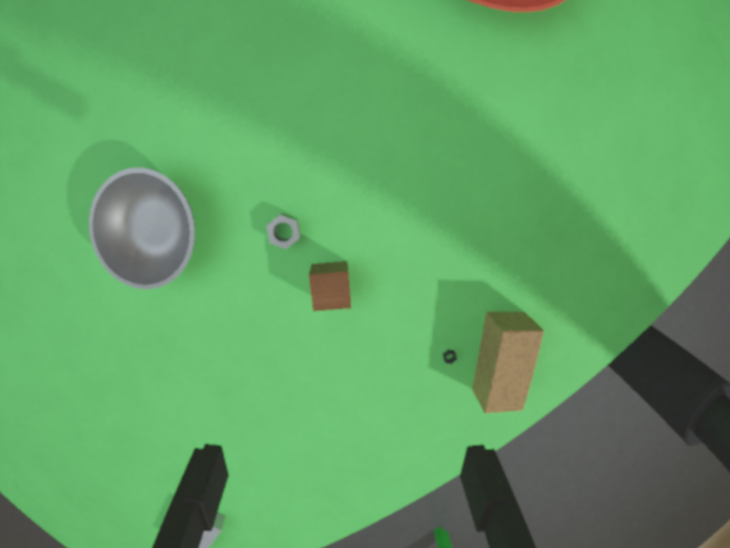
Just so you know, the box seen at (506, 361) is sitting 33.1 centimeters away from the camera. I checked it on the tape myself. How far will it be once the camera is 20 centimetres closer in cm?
13.1 centimetres
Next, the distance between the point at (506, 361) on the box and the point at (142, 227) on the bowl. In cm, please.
Approx. 34.5 centimetres
